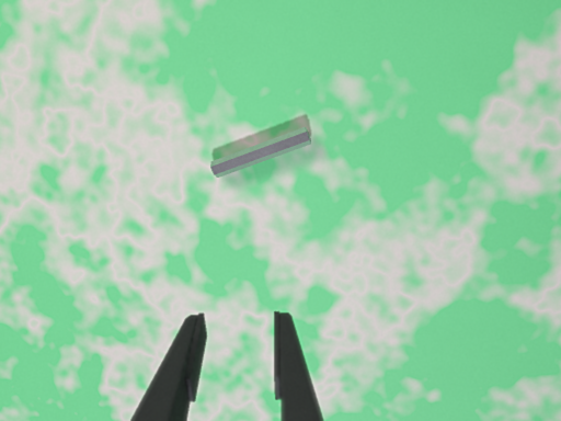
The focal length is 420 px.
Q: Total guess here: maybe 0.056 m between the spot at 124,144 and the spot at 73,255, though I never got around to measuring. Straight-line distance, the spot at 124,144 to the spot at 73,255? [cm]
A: About 6.4 centimeters apart.
